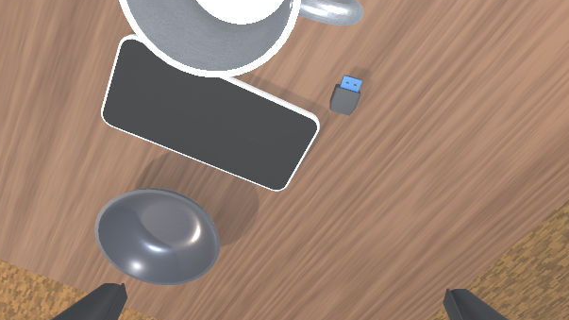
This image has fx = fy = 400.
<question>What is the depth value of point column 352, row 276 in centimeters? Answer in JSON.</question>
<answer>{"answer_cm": 40}</answer>
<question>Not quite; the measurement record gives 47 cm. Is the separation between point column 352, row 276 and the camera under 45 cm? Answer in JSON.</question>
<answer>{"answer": false}</answer>
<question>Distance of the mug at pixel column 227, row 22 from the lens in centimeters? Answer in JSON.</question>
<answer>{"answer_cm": 32}</answer>
